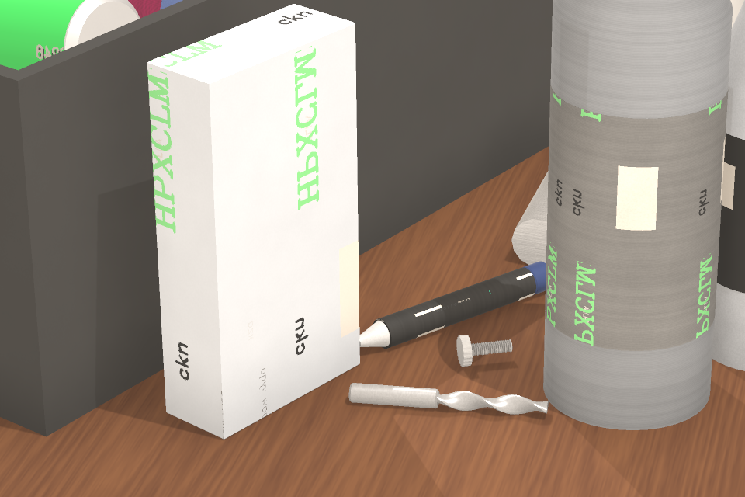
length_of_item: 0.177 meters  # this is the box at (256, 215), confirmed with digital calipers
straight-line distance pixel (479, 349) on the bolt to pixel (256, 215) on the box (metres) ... 0.144
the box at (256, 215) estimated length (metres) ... 0.177
